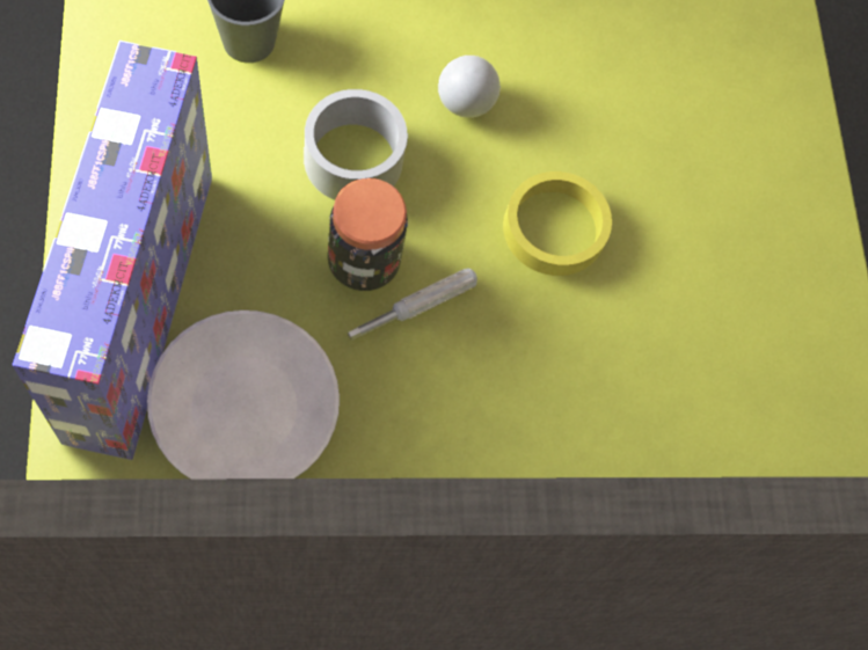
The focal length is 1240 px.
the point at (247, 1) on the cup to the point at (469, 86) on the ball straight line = 0.233 meters.
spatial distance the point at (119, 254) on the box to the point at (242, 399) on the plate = 0.214 meters.
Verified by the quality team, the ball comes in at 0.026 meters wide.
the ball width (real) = 0.026 meters.
